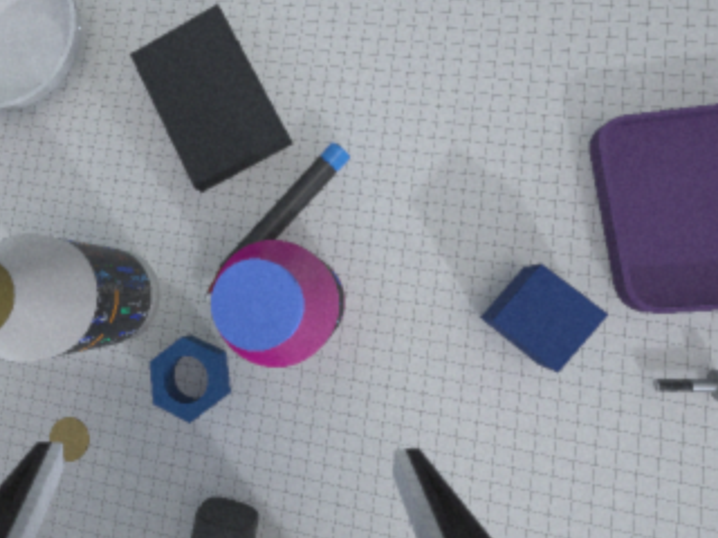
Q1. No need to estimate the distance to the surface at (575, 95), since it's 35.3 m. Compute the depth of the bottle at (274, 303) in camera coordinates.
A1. 20.7 cm

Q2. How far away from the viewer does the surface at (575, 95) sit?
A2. About 35.3 cm, going by the photo. Is 35.3 m a typo?

